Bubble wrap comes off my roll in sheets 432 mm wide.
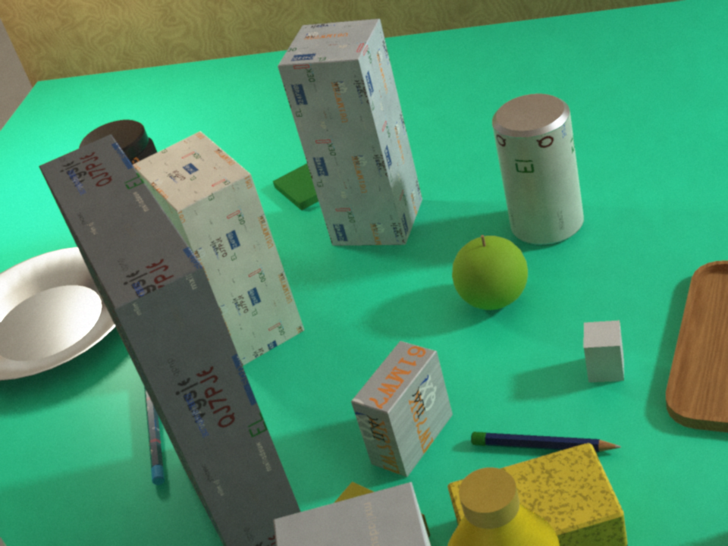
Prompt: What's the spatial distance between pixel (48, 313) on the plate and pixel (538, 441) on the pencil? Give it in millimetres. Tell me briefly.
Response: About 517 mm.

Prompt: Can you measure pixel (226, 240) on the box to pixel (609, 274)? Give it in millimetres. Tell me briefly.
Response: Straight line: 325 mm.

